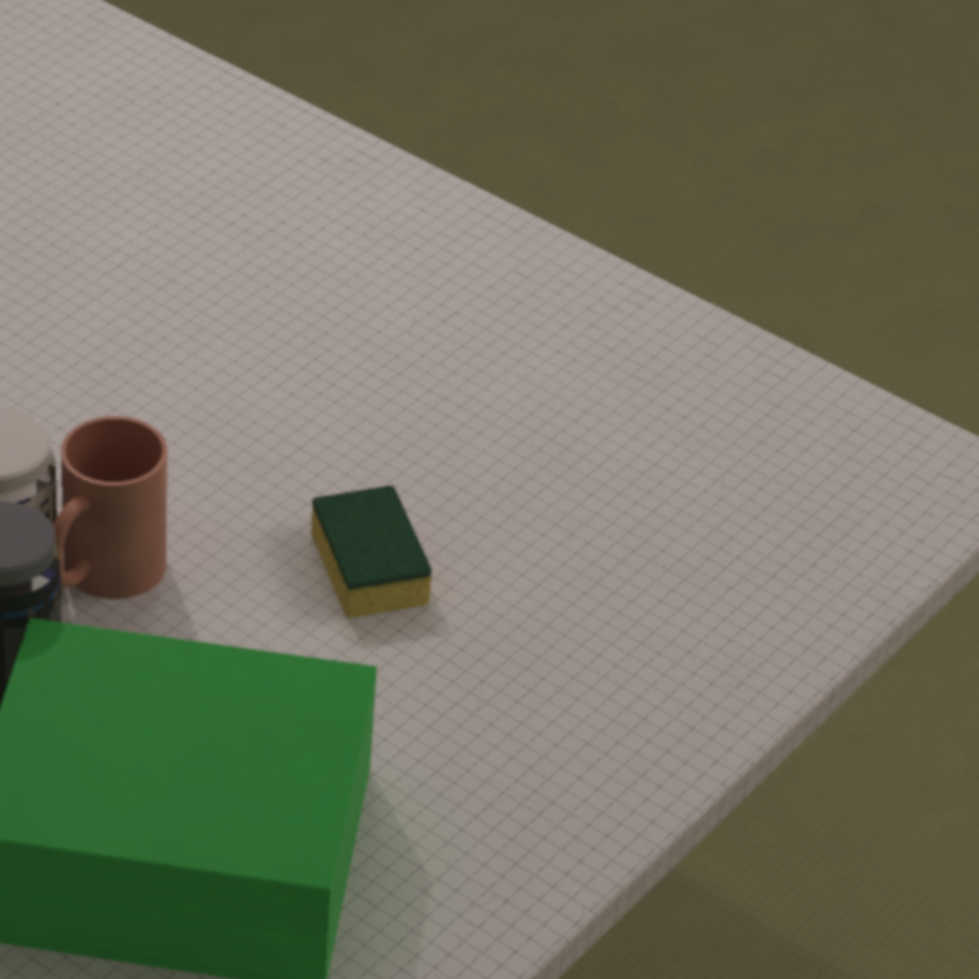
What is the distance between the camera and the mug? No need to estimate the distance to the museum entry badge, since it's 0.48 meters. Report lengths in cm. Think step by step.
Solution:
Physical size ≈ 11.8 cm
Opposite edges: (109, 416), (109, 598)
Apparent size = 598 − 416 = 182 px
Focal length ≈ 3120 px
Distance = focal length × physical size ÷ apparent size = 3120 × 11.8 ÷ 182 = 202.3 cm
